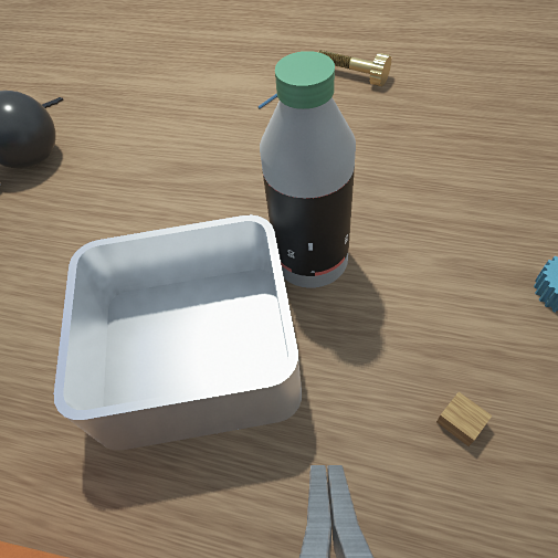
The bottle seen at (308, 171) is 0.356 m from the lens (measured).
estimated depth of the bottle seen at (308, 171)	0.356 m
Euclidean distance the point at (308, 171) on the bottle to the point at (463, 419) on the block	0.227 m
